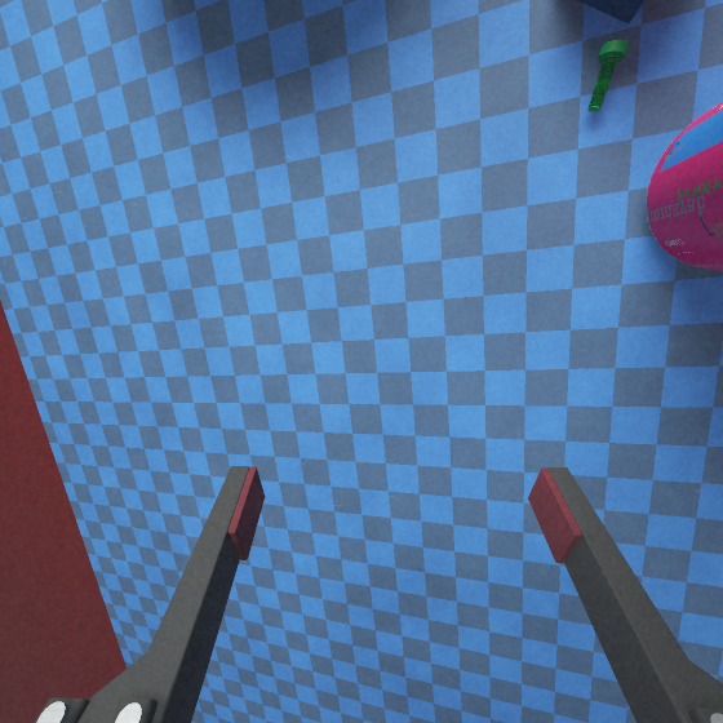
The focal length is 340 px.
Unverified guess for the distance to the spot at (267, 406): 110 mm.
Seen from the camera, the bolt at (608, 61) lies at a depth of 136 mm.
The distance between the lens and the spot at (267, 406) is 234 mm.
